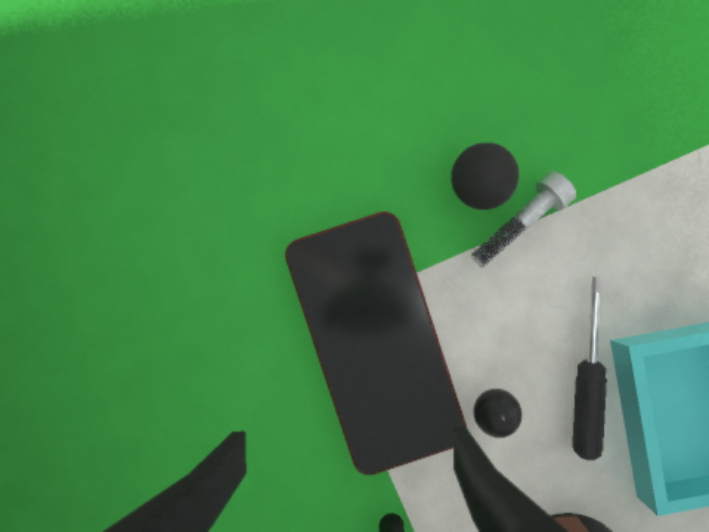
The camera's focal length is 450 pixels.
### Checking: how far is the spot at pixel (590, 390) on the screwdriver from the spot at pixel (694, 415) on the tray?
7.9 cm

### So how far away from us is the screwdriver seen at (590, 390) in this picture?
26.9 cm

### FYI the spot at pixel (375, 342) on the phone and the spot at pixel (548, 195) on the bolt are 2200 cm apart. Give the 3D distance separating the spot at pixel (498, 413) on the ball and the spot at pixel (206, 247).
20.7 cm

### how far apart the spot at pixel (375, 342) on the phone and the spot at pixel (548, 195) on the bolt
2200 cm can't be right. It looks like about 13.8 cm.

